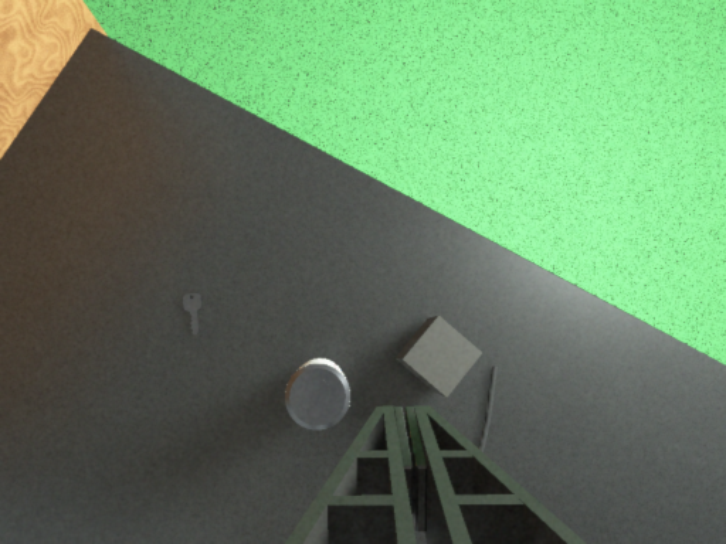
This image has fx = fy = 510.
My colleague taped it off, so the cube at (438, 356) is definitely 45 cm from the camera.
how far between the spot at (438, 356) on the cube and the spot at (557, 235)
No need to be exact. ~108 cm
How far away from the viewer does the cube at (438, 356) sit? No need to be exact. 45 cm
